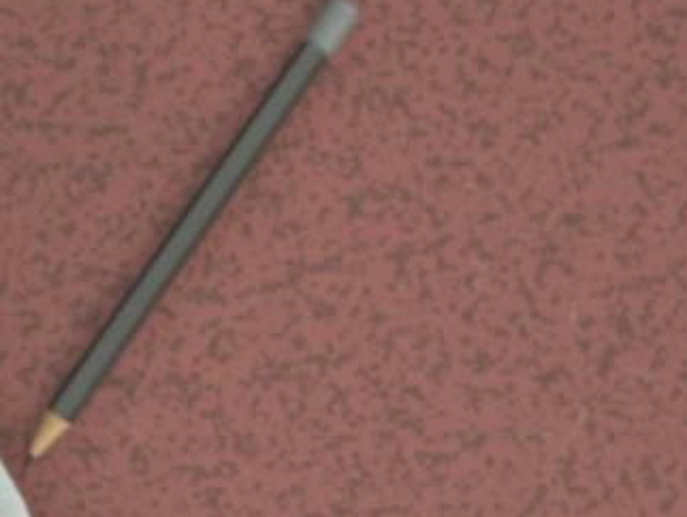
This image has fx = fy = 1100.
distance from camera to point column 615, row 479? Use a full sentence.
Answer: Seen from the camera, point column 615, row 479 lies at a depth of 26.9cm.
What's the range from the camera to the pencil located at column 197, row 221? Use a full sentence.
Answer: The camera sees the pencil located at column 197, row 221 at a depth of 25.4cm.
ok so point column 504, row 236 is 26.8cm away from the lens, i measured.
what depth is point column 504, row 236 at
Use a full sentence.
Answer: Relative to the camera, point column 504, row 236 sits at a depth of 26.8cm.
